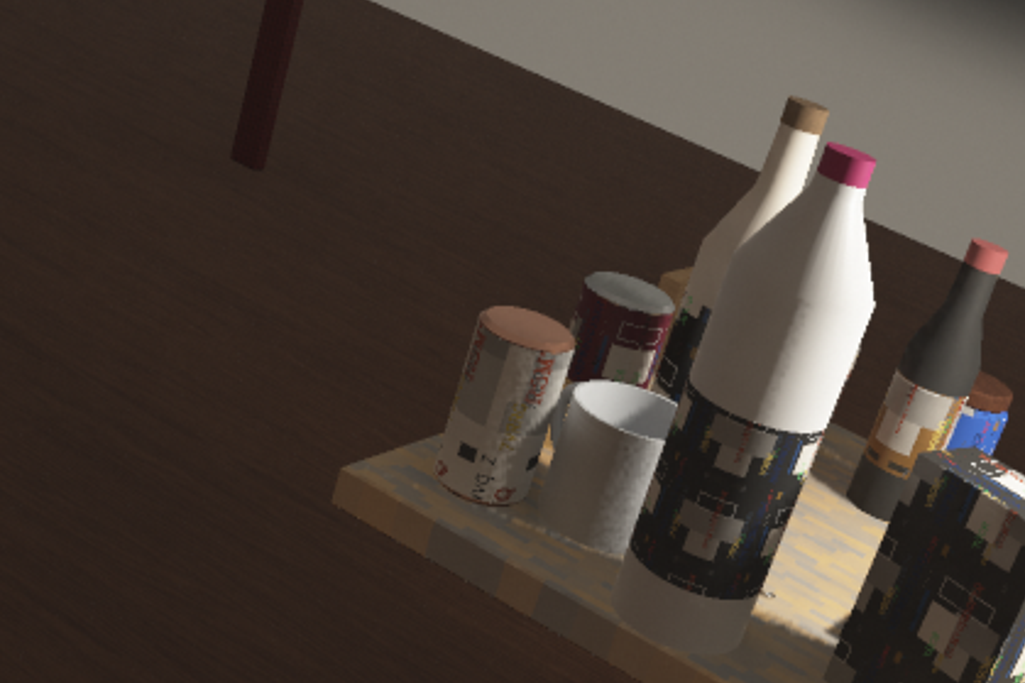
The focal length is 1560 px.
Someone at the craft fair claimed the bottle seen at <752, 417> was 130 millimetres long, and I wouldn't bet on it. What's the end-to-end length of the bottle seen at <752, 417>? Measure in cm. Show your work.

Depth ≈ 90.9 cm
Endpoints: (666, 645), (851, 150)
Apparent size = √((851 − 666)² + (645 − 150)²) = 528 px
True size = depth × apparent size / focal length = 90.9 × 528 / 1560 = 30.8 cm
